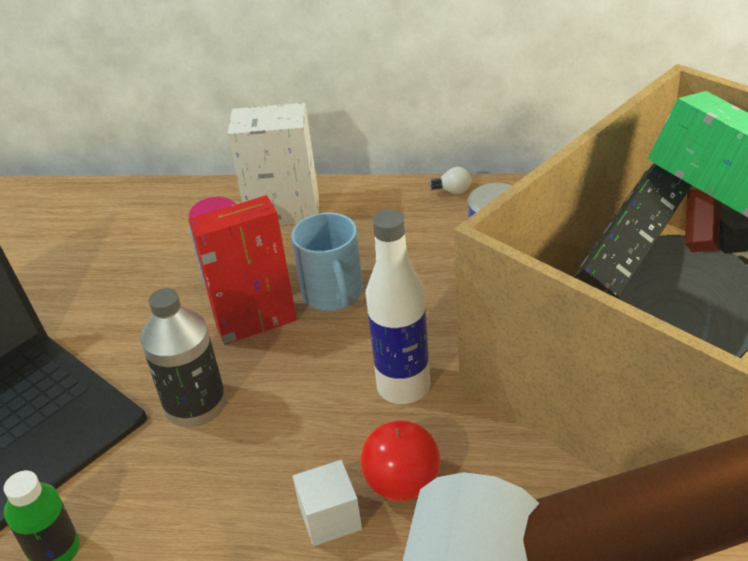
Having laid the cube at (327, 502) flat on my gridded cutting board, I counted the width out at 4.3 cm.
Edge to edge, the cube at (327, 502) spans 4.3 cm.
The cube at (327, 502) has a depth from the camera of 72.7 cm.
